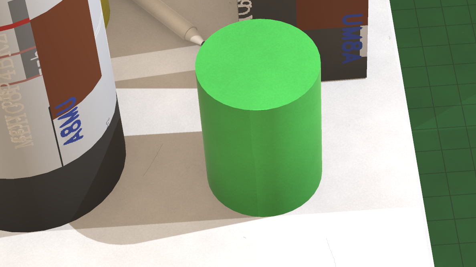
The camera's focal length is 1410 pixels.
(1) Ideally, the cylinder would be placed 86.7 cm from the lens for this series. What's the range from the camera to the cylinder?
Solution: 60.1 cm.
